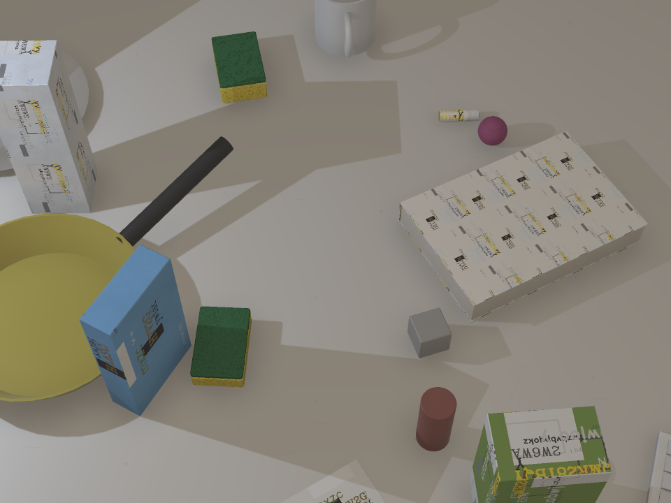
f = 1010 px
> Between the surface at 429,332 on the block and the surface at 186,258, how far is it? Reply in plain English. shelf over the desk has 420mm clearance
I'd say 302mm.
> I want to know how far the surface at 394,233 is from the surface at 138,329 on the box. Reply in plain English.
I'd say 358mm.
